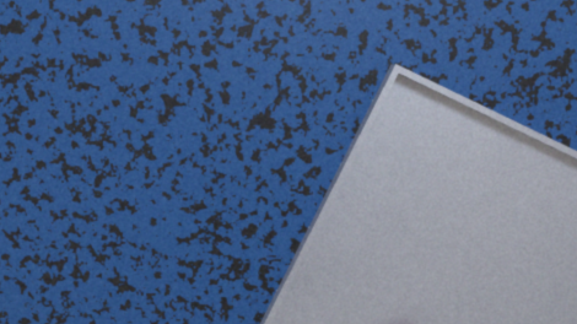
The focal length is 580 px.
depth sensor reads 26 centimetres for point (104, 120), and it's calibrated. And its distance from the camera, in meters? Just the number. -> 0.26
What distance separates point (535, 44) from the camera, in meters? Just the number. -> 0.261
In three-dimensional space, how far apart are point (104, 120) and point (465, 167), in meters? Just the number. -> 0.164
